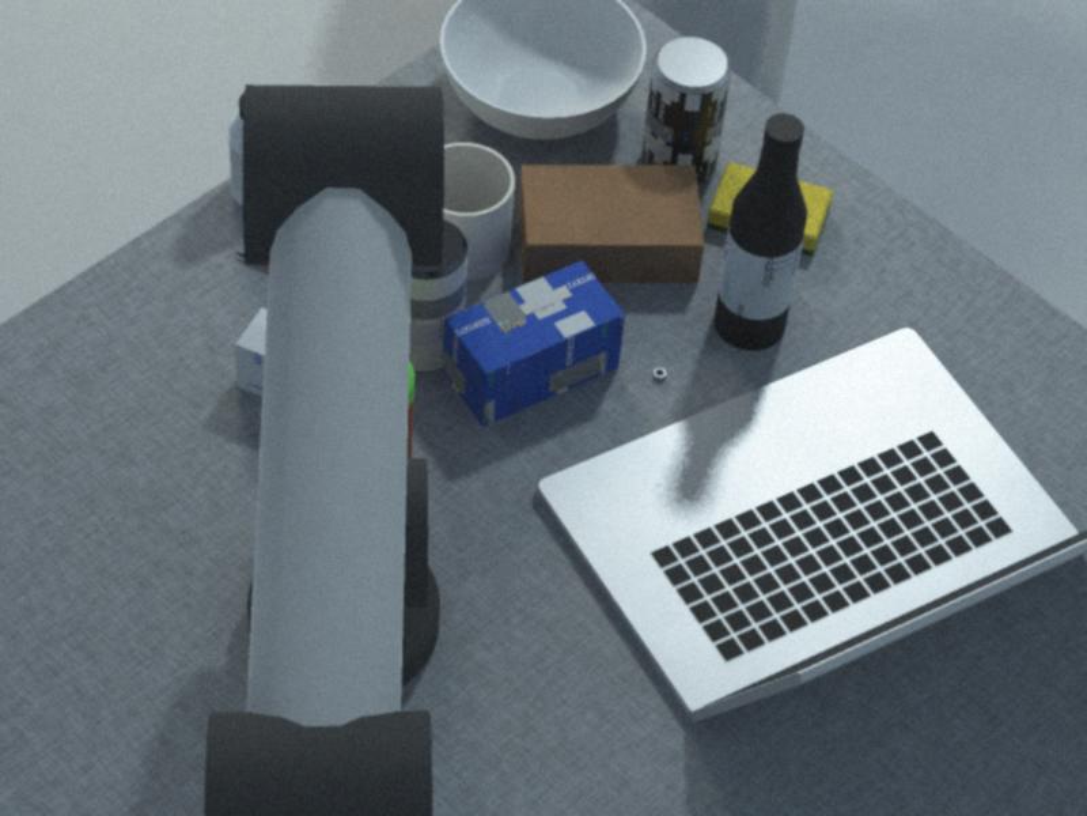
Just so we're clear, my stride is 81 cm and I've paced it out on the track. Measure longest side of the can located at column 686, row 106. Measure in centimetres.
~11 cm
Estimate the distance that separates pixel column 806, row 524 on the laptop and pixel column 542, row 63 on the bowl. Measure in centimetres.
~54 cm
